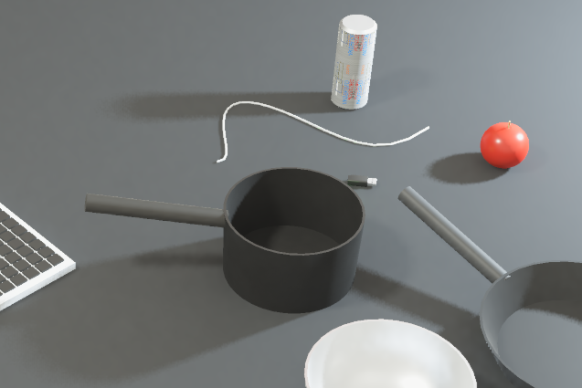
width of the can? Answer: About 0.05 m.
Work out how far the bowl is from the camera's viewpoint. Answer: About 1.38 m.
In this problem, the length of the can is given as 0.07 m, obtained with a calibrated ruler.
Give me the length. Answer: 0.07 m.
